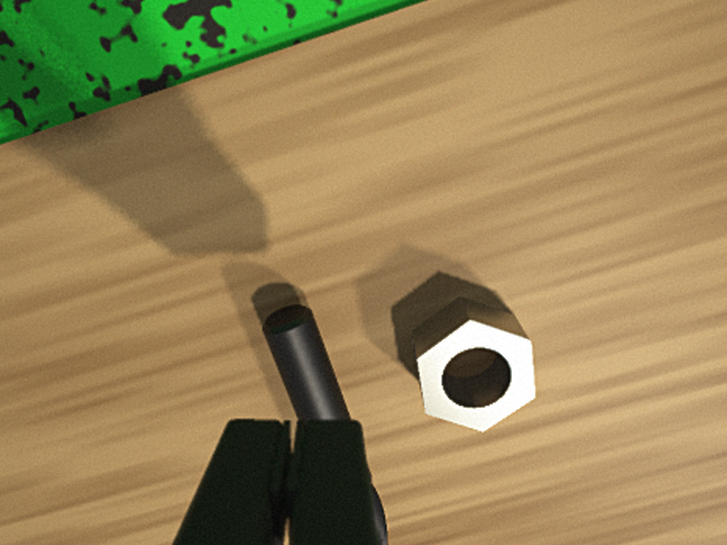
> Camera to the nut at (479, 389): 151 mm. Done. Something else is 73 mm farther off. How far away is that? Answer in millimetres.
It works out to 224 mm.
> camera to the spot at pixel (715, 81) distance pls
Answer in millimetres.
131 mm from the camera.
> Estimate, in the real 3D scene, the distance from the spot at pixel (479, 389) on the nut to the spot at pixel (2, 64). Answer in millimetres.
130 mm
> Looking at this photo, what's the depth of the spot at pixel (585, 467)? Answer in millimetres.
Depth: 169 mm.
